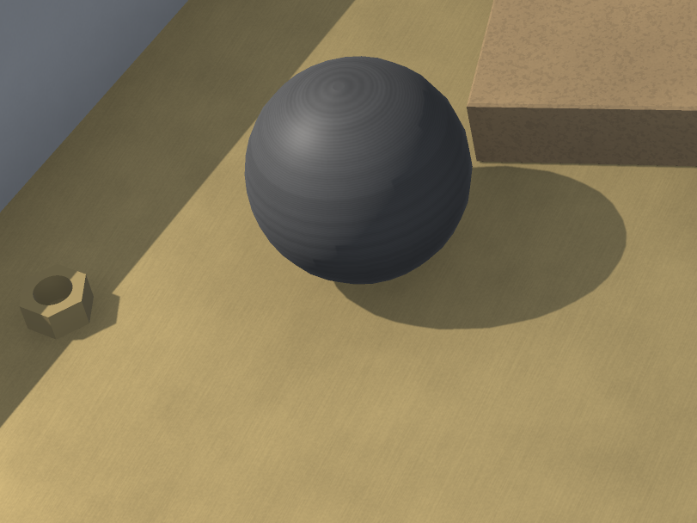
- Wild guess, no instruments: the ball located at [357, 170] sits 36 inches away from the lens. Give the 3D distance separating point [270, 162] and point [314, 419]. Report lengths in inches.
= 2.9
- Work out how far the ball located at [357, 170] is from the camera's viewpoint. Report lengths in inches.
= 28.7
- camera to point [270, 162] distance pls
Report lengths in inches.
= 29.2
